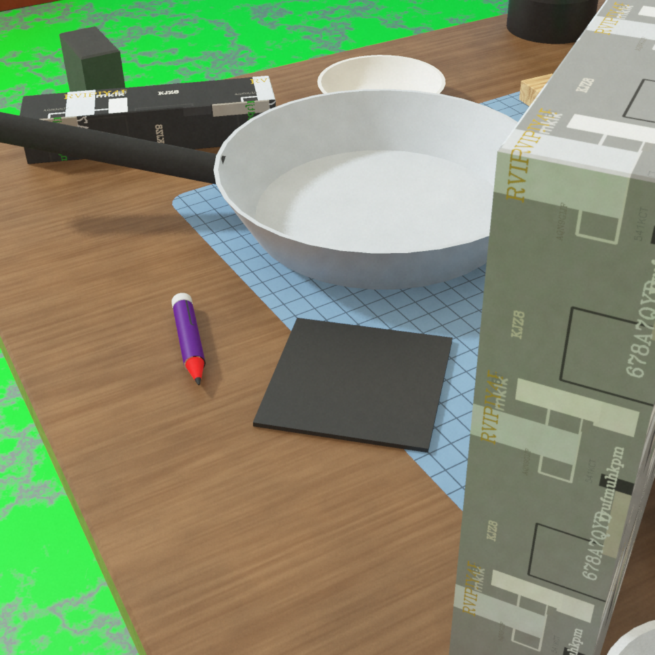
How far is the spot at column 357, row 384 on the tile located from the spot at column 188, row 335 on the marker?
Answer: Around 4.3 inches.
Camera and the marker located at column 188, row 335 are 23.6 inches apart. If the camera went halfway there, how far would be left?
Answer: 11.8 inches.
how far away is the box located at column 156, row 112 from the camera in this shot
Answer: Around 31 inches.
